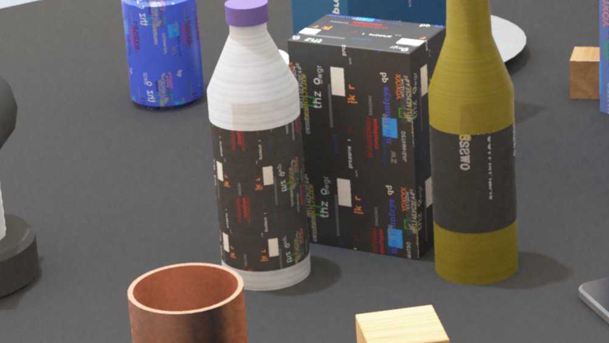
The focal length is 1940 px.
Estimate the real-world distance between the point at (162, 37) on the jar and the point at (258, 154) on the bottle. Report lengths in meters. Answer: 0.4
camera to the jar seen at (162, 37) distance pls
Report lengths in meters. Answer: 1.7
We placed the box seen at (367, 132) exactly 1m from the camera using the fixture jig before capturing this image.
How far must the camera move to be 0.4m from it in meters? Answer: 0.6
